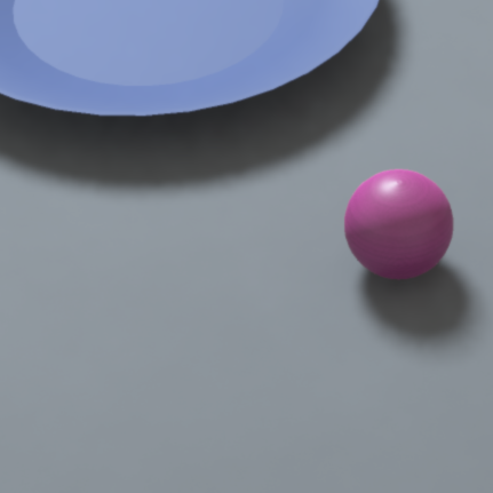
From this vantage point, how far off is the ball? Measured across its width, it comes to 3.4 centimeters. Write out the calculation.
True size = 3.4 cm (your figure)
Endpoints: (344, 224), (453, 224)
Size in pixels = 453 - 344 = 109 px
Focal length ≈ 2440 px
Depth = focal length × true size / size in pixels = 2440 × 3.4 / 109 = 76.1 cm
